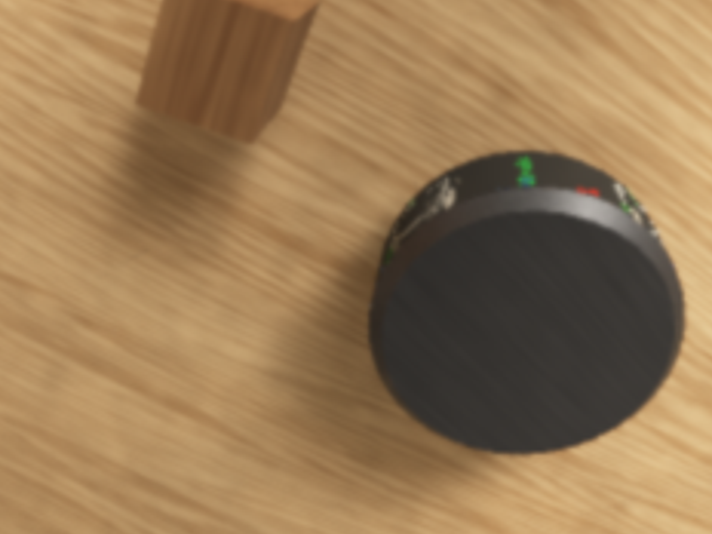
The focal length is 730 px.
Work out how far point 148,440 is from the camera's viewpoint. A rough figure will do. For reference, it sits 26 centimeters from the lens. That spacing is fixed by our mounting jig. 26 centimeters
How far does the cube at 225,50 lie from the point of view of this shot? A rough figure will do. 16 centimeters
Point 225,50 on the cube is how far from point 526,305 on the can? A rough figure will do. 9 centimeters
